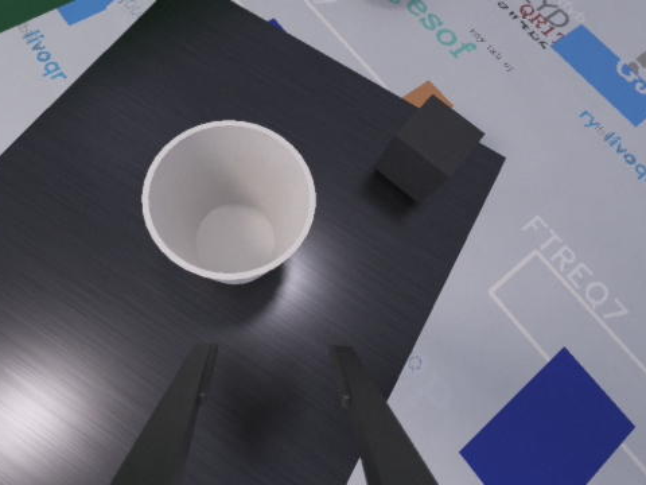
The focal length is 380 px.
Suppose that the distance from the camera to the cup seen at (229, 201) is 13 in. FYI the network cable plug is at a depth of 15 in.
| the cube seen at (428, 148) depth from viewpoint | 13 in |
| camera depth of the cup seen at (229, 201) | 13 in |
